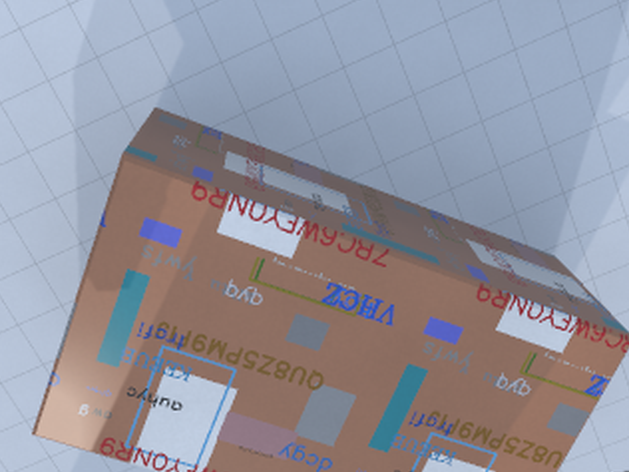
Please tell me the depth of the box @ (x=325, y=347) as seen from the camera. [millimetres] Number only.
155

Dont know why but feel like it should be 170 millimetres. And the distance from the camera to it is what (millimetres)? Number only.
155

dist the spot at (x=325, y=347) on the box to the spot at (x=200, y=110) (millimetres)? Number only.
66

